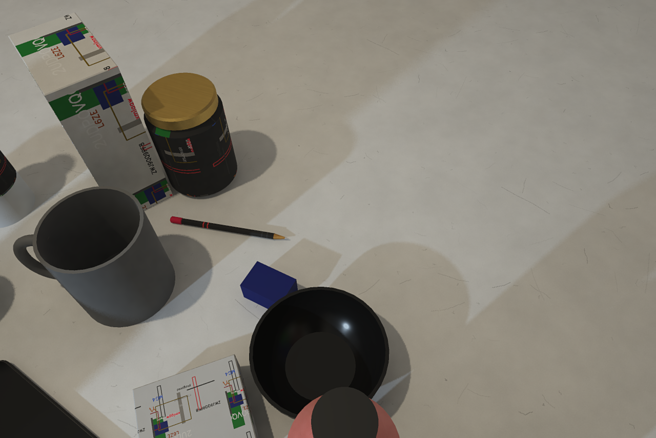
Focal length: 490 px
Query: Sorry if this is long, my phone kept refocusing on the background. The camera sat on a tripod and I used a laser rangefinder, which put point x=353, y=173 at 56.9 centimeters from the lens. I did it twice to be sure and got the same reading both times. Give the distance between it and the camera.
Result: 56.9 centimeters
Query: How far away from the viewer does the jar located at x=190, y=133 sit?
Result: 47.4 centimeters
